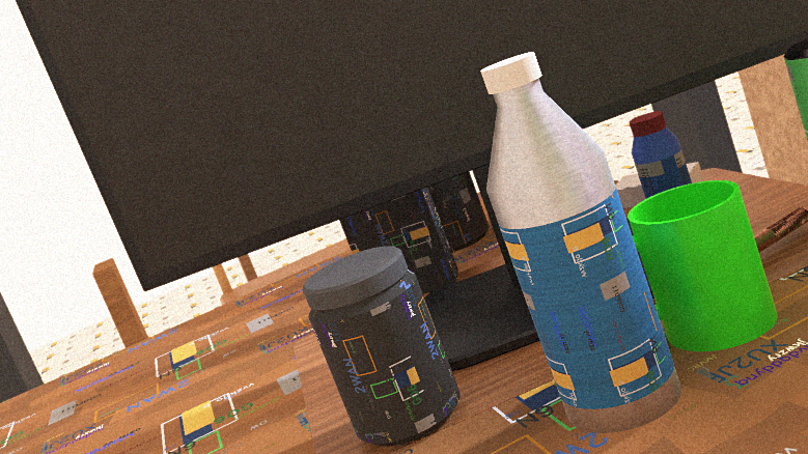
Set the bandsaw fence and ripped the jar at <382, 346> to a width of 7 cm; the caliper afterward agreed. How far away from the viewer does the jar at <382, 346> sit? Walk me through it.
Real span = 7.0 cm (your figure)
Opposite edges: (329, 368), (435, 326)
Apparent span = √((435 − 329)² + (368 − 326)²) = 114 px
Focal length ≈ 880 px
Depth = focal length × real span / apparent span = 880 × 7.0 / 114 = 54.0 cm
